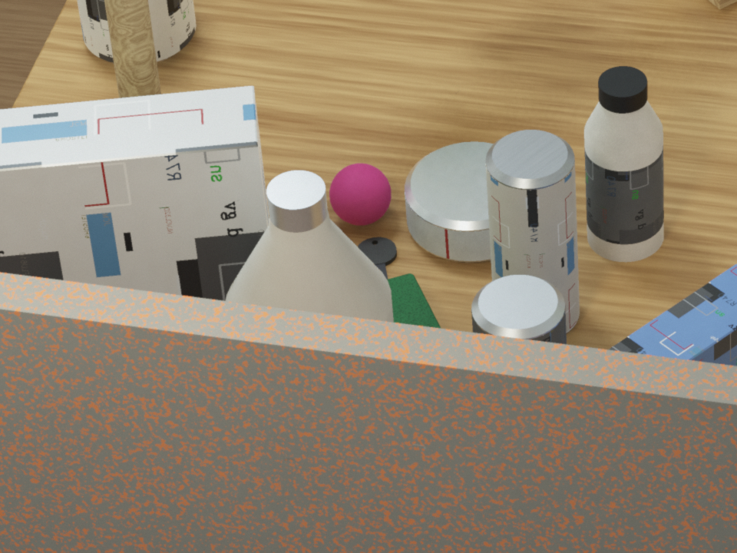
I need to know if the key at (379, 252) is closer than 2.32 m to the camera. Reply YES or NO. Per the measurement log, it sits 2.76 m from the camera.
NO.
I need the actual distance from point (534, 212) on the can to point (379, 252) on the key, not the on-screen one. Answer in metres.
0.23
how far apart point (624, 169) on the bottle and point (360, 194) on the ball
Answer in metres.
0.23
